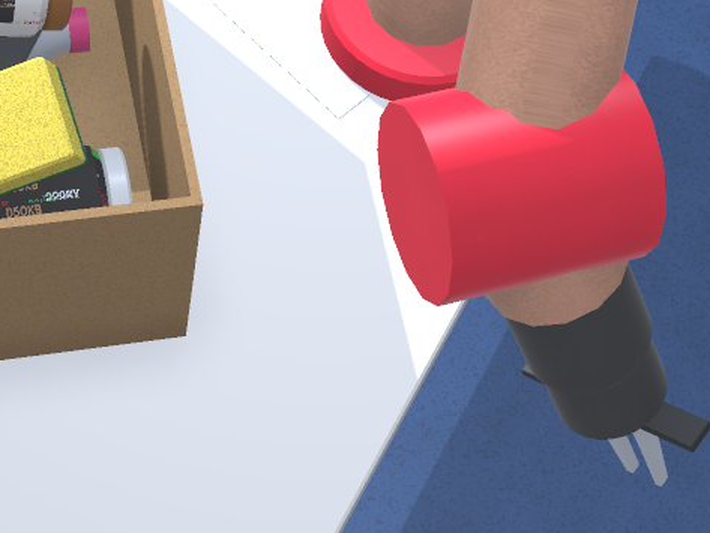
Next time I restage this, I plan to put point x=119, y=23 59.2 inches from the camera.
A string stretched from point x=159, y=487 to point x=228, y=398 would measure 2.9 inches.
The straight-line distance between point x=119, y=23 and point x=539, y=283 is 19.7 inches.
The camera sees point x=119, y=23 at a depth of 57.6 inches.
